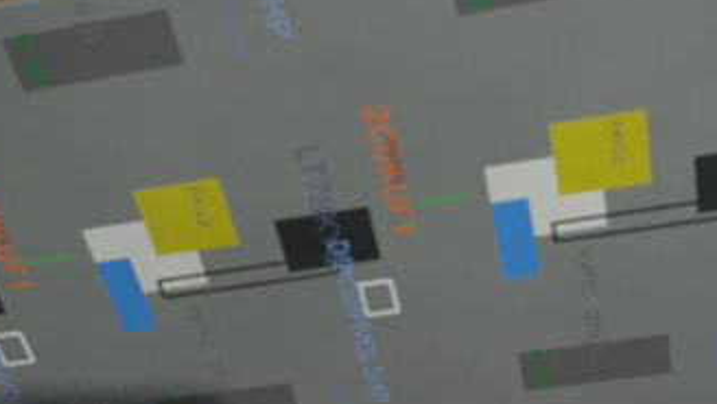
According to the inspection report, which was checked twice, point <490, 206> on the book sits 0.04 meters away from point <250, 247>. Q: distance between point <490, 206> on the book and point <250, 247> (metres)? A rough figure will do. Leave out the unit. 0.04
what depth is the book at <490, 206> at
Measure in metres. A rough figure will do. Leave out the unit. 0.1
